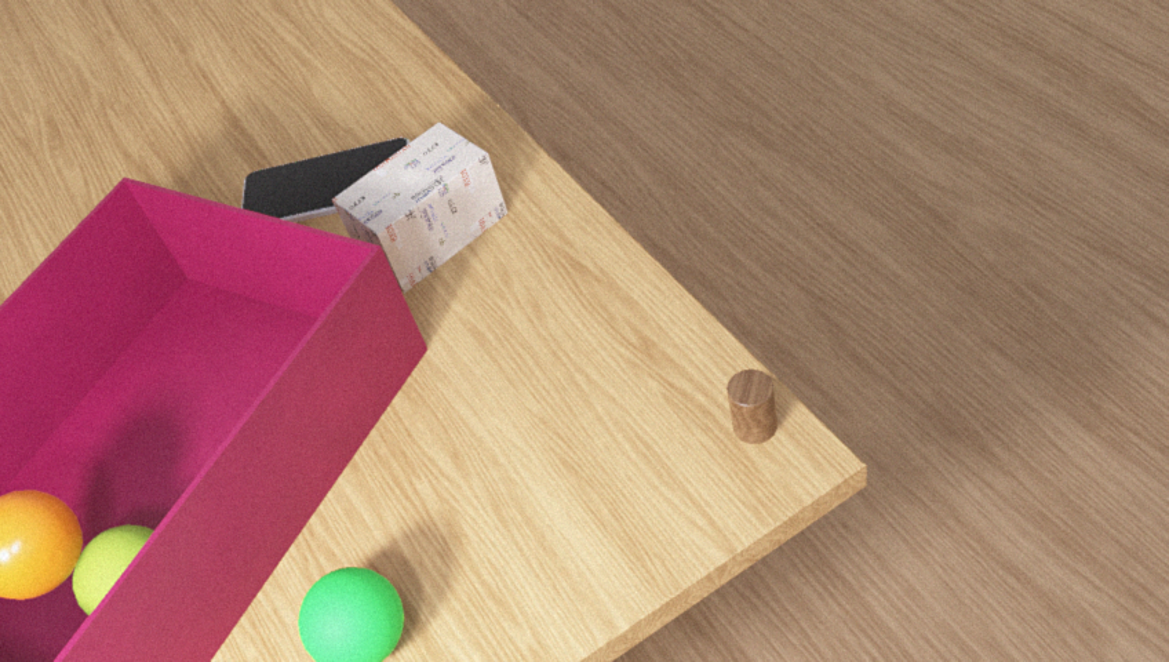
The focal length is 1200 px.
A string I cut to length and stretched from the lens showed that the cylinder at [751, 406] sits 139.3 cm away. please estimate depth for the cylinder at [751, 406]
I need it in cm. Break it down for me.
Distance from the camera = 139.3 cm (from the question)
Answer: 139.3 cm
